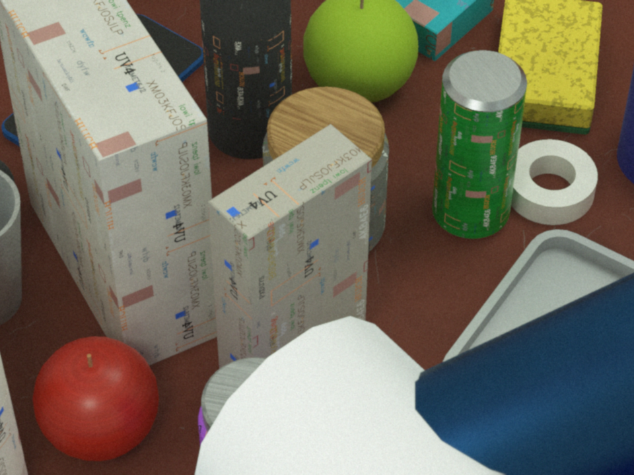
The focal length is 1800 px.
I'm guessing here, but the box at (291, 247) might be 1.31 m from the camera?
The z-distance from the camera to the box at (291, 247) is 1.03 m.
